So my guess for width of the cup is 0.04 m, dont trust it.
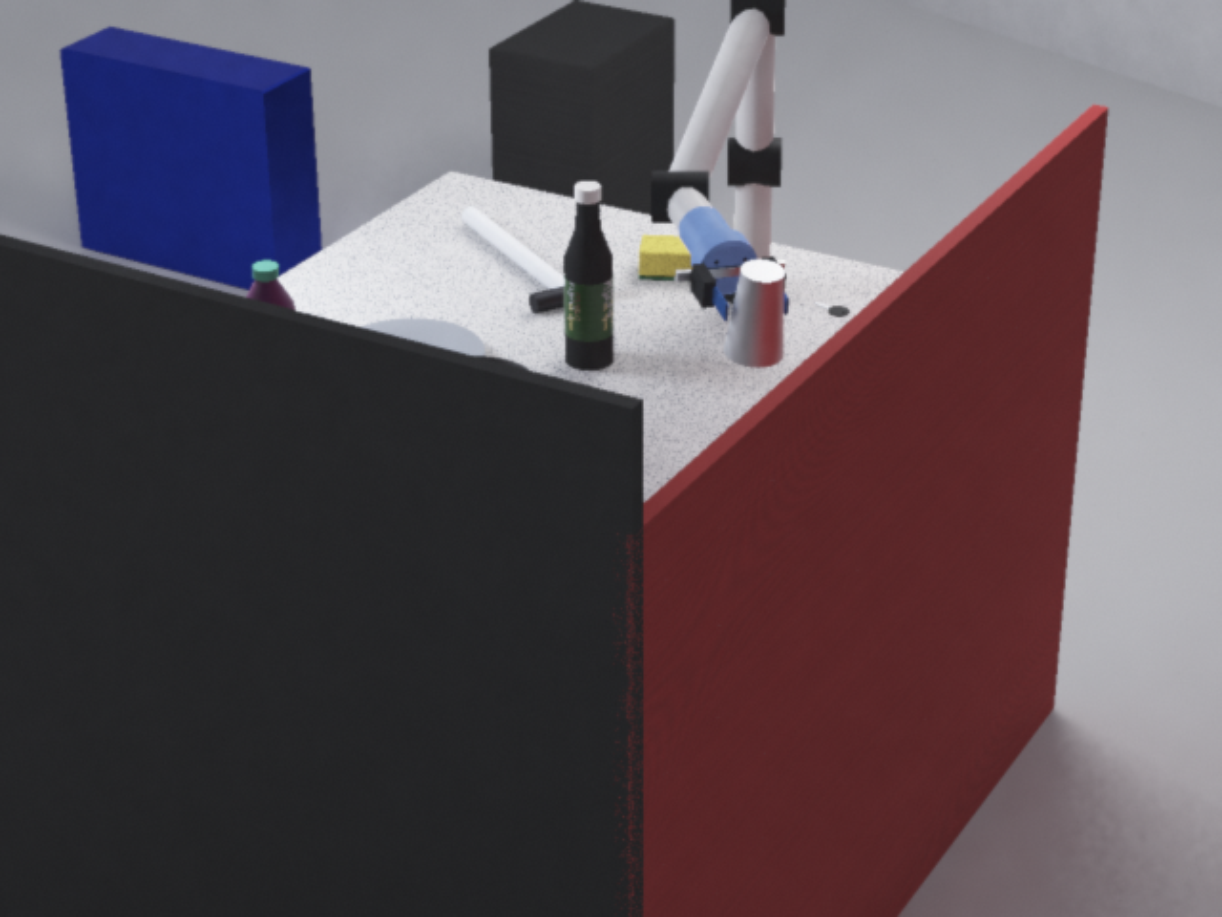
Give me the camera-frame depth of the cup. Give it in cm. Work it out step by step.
Actual size ≈ 5.6 cm
Edges: (732, 314), (783, 314)
Apparent size = 783 - 732 = 51 px
Focal length ≈ 2630 px
Depth = focal length * actual size / apparent size = 2630 * 5.6 / 51 = 288.8 cm
